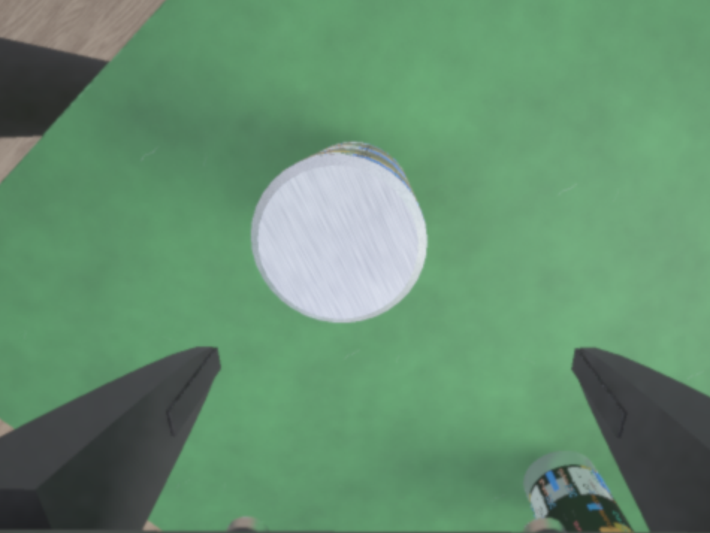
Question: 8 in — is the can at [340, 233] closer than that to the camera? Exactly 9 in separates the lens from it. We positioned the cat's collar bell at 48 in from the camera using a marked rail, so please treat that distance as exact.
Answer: No

